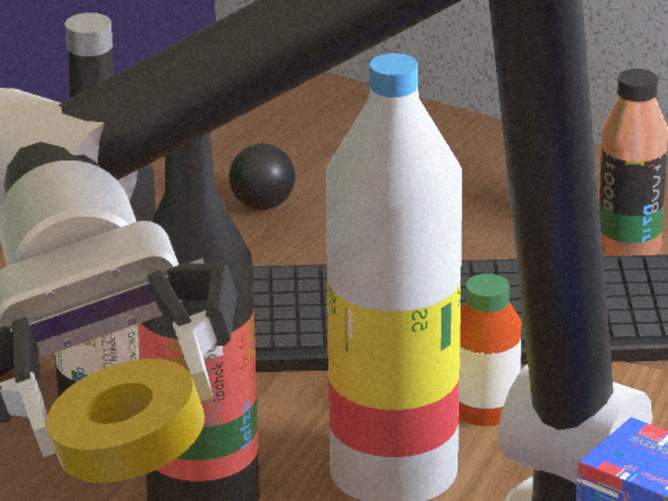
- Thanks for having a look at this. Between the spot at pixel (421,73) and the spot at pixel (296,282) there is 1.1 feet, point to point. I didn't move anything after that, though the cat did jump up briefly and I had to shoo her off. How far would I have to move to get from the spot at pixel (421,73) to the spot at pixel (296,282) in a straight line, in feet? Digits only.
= 1.1
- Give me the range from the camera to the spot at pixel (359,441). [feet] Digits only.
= 5.9
